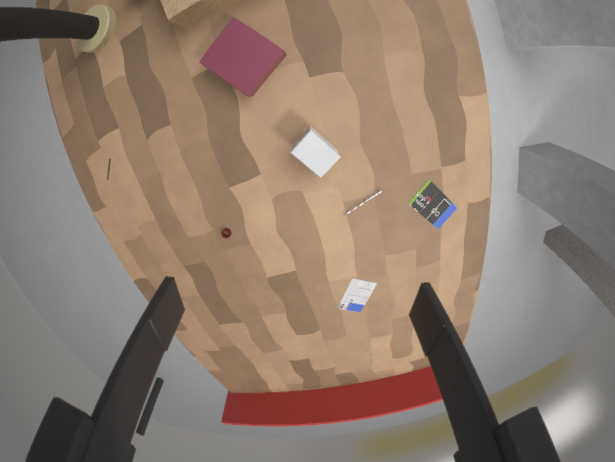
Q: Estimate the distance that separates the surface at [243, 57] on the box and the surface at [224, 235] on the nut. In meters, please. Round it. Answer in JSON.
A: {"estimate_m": 0.29}
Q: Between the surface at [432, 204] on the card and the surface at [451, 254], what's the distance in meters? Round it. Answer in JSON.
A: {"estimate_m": 0.13}
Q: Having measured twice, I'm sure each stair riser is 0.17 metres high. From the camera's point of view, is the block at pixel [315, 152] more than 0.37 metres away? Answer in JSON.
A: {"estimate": false}
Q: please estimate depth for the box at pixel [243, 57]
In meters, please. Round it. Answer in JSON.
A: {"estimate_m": 0.27}
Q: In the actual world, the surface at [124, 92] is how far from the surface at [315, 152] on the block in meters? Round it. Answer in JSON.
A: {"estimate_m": 0.34}
